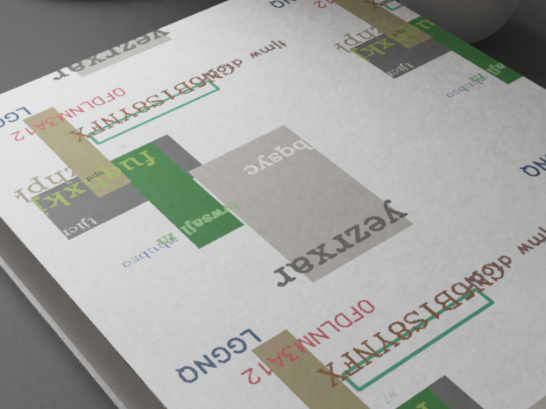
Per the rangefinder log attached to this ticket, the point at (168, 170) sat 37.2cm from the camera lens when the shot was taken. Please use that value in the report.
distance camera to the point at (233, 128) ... 39cm
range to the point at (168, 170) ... 37.2cm
